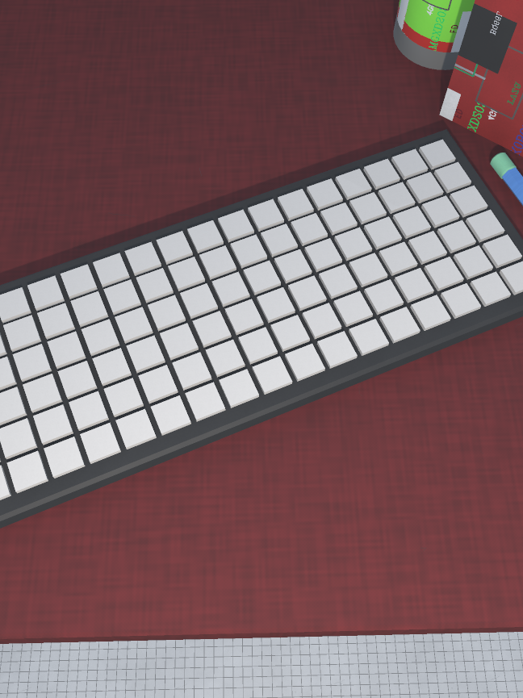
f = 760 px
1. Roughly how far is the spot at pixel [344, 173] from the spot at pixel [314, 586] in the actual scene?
Roughly 0.241 m
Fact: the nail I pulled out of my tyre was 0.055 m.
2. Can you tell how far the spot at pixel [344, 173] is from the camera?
Roughly 0.458 m
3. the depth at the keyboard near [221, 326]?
Roughly 0.409 m
